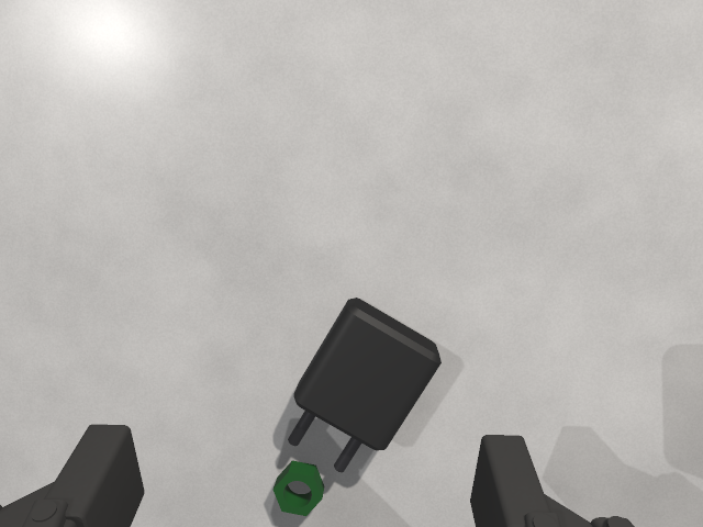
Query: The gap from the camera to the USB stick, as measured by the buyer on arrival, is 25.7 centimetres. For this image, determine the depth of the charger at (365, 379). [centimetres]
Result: The charger at (365, 379) sits about 17.6 centimeters away.
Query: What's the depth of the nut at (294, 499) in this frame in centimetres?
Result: About 20.1 centimeters.
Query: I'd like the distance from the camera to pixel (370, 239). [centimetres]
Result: 18.9 centimeters.
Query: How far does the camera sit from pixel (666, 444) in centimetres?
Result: I'd estimate 19.4 centimeters.
